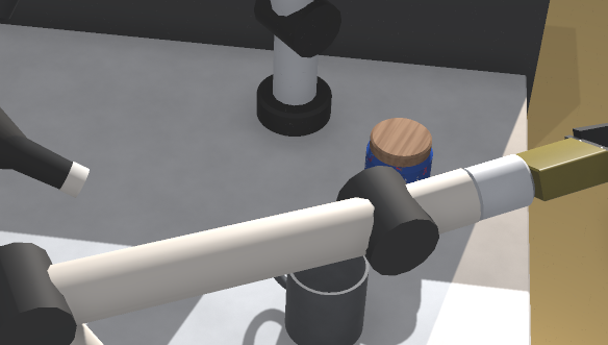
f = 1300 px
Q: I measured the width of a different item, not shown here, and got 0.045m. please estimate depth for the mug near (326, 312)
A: 1.22m.
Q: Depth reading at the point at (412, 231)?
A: 0.993m.
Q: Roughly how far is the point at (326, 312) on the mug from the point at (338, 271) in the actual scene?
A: 0.076m.
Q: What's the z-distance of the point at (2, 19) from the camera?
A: 1.102m.
